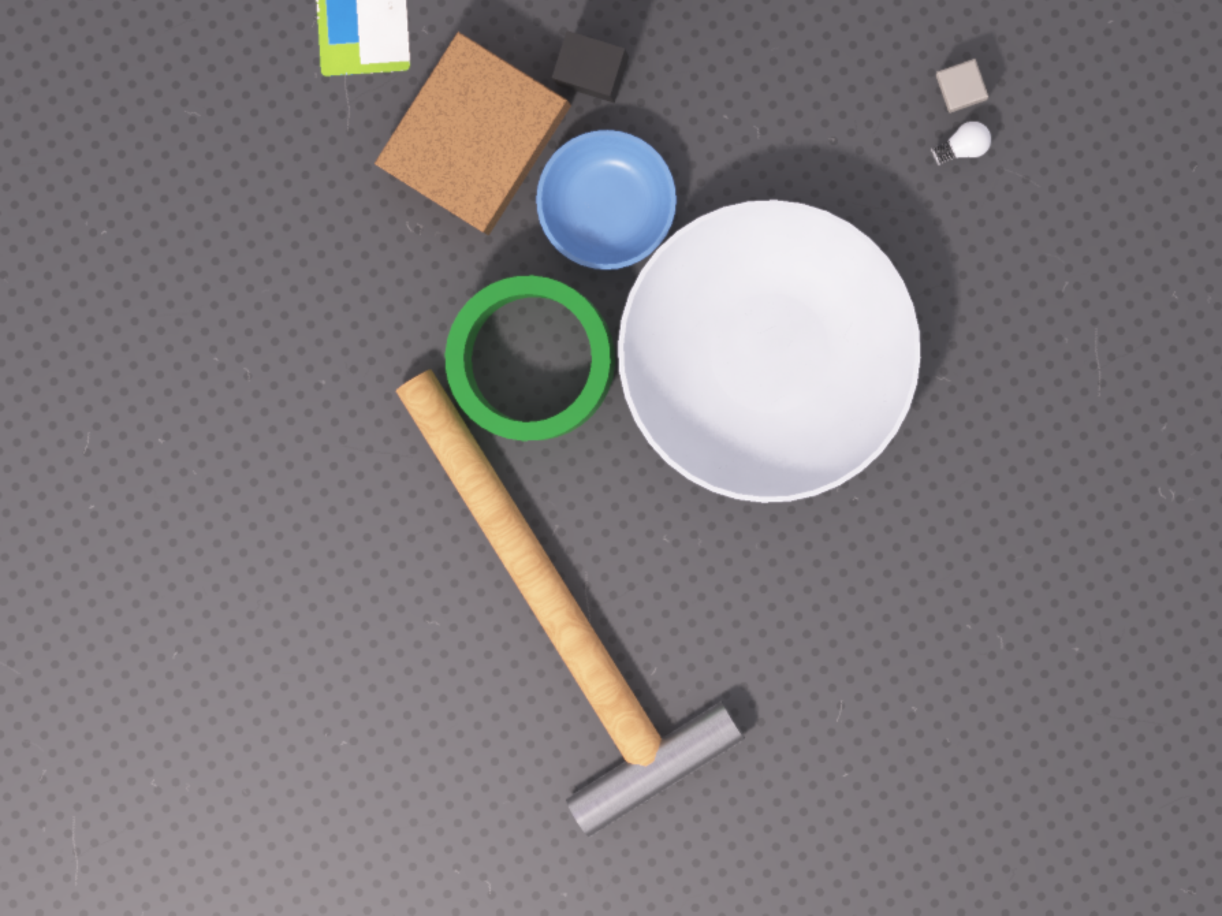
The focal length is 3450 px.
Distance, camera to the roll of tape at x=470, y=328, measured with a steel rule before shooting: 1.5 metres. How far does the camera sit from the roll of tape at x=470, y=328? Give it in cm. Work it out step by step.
Depth ~ 150.0 cm, as given
Answer: 150.0 cm
